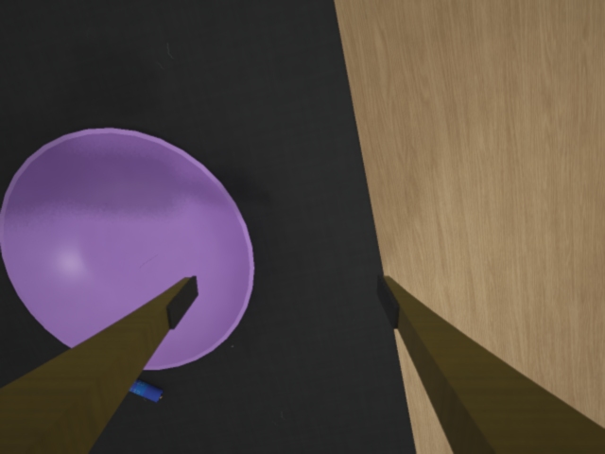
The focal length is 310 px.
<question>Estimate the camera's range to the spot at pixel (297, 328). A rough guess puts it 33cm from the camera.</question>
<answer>27cm</answer>
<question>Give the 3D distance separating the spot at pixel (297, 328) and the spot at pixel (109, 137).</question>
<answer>21cm</answer>
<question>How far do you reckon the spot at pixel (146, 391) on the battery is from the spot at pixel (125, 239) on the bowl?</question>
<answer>15cm</answer>
